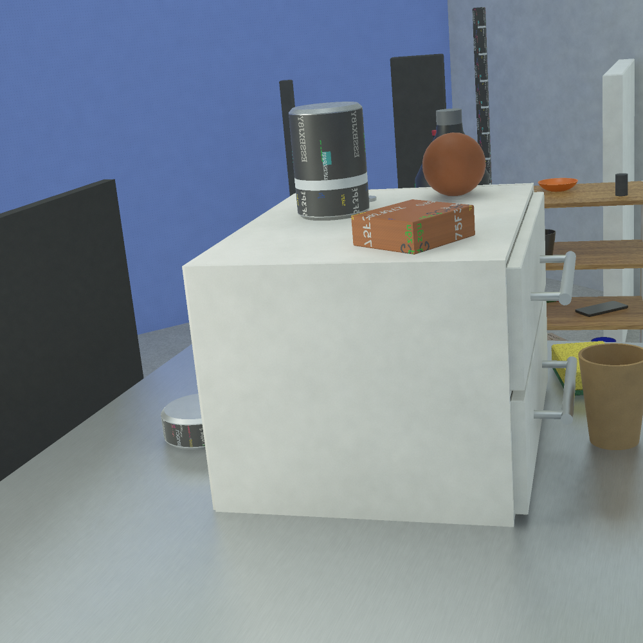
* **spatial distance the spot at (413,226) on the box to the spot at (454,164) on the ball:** 23.2cm
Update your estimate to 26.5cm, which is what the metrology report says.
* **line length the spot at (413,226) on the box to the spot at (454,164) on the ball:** 26.5cm
